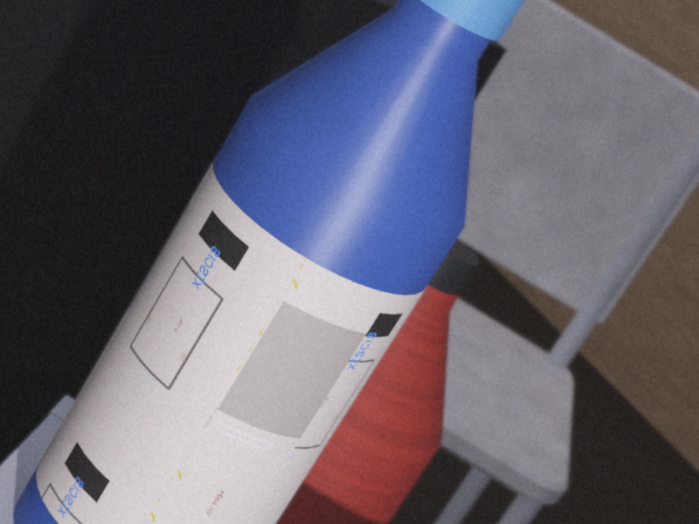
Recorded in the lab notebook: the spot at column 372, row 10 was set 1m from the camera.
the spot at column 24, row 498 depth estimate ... 0.54m
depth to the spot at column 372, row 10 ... 1m
